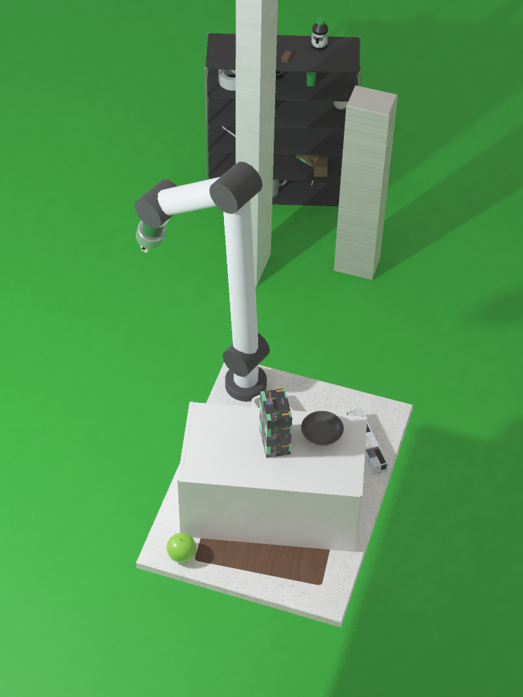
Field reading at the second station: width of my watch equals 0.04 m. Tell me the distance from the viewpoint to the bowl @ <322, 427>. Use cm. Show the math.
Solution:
Physical size ≈ 11.2 cm
Edges: (301, 428), (343, 428)
Apparent size = 343 − 301 = 42 px
Focal length ≈ 1520 px
Depth = focal length × physical size ÷ apparent size = 1520 × 11.2 ÷ 42 = 405.3 cm
